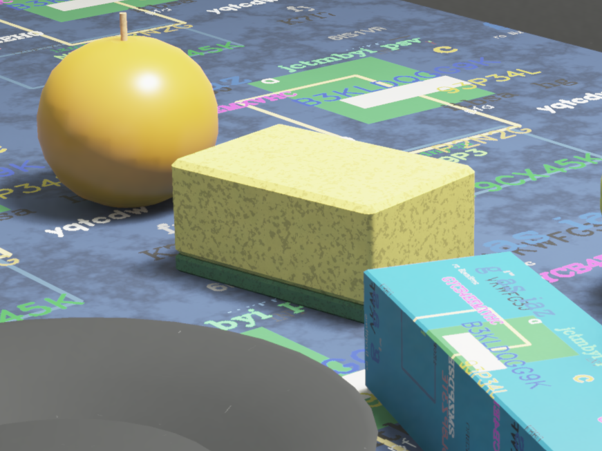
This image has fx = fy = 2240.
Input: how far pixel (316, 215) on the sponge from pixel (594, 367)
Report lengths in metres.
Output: 0.157
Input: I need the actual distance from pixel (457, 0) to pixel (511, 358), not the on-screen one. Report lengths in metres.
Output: 4.504
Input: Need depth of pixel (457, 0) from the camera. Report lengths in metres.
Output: 5.043
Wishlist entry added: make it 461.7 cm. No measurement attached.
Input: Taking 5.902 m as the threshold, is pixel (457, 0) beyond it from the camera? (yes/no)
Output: No
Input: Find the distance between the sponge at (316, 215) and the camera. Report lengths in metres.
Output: 0.709
